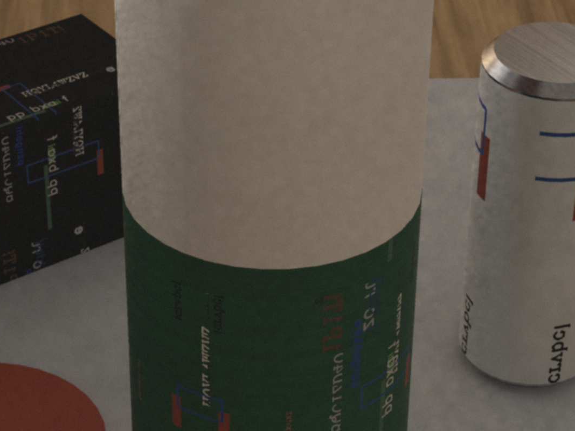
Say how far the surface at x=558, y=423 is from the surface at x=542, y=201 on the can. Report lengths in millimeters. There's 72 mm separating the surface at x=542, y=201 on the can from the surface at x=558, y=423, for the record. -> No need to estimate: it's 72 mm.
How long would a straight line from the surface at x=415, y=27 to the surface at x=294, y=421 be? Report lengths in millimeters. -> 99 mm
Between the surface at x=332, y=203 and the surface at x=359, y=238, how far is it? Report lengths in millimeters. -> It comes to 13 mm.
